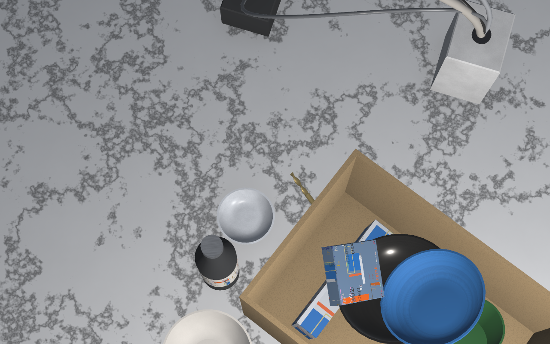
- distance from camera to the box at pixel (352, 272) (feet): 4.2
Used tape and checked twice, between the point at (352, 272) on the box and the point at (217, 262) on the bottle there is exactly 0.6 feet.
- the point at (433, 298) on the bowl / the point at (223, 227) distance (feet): 1.2
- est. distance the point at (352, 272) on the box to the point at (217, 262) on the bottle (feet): 0.6
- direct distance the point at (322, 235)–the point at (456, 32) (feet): 1.2
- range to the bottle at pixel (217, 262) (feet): 4.2
